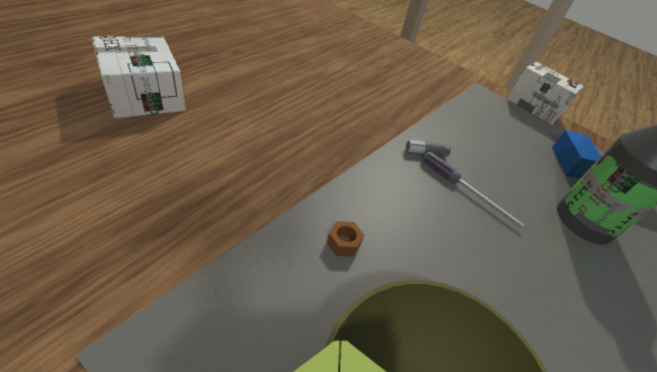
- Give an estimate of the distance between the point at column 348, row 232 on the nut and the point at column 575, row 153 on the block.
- about 32.3 centimeters
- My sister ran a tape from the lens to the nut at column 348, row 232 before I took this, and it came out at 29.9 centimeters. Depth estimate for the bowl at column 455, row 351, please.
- about 22.6 centimeters
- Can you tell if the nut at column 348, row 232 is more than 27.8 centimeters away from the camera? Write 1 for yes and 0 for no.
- 1
